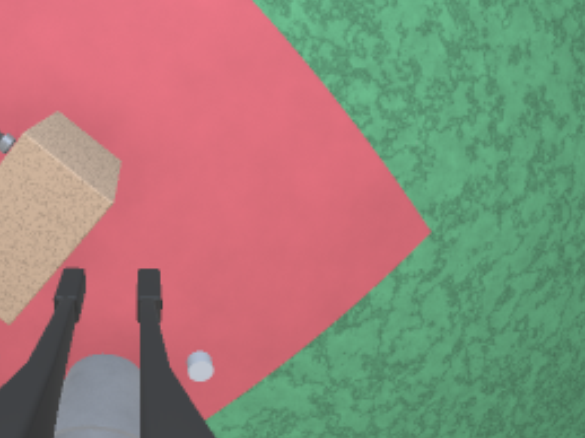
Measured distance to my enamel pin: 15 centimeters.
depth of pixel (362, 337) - 151 centimeters
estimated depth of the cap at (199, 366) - 34.7 centimeters
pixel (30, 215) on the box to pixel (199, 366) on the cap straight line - 19.1 centimeters
